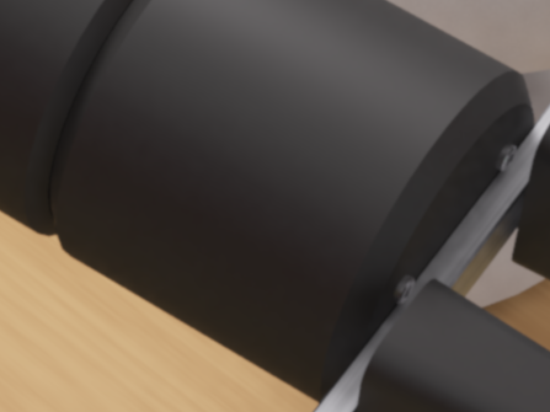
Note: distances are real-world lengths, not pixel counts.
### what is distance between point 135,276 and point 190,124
About 33 millimetres

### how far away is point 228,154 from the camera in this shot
About 547 millimetres

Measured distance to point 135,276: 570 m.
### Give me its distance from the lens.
It looks closer to 567 millimetres, so I'd double-check that 570 m.

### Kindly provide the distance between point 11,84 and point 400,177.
About 71 millimetres

